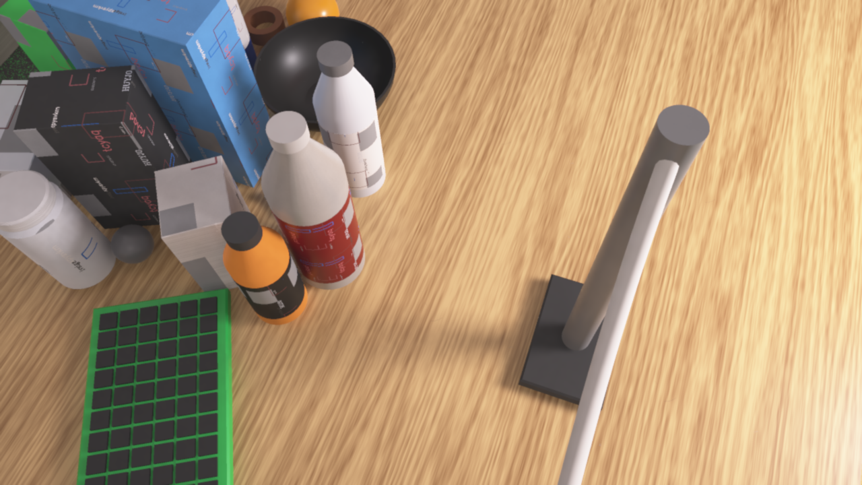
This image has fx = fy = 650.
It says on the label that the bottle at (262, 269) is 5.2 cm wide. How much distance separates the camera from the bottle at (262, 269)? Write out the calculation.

True span ~ 5.2 cm (from the question)
Opposite edges: (236, 284), (288, 250)
Apparent span = sqrt((288 - 236)**2 + (284 - 250)**2) = 62 px
Distance = focal length * true span / apparent span = 650 * 5.2 / 62 = 54.5 cm
